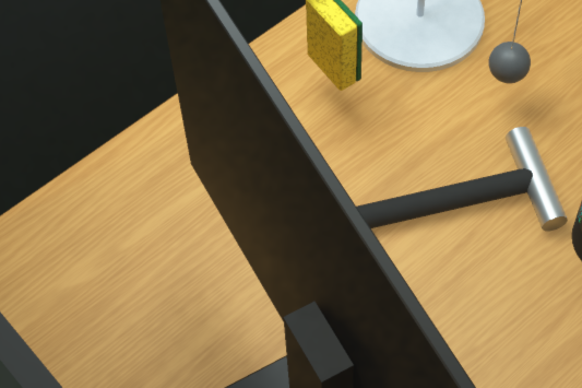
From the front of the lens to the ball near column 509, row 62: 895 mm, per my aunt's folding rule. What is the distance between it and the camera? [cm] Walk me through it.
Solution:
Depth ≈ 89.5 cm (given)
No estimate is needed, so the answer is 89.5 cm.
